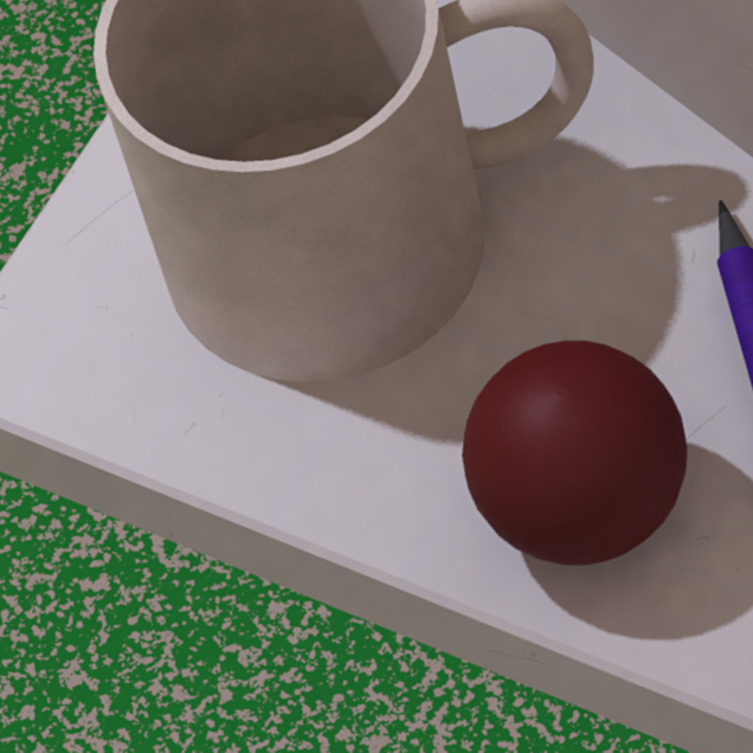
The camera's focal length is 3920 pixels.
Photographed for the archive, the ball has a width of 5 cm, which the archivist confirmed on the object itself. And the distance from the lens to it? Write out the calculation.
Actual size = 5.0 cm (your figure)
Edge pixels: (468, 417), (680, 488)
Apparent size = √((680 − 468)² + (488 − 417)²) = 224 px
Distance = focal length × actual size / apparent size = 3920 × 5.0 / 224 = 87.5 cm
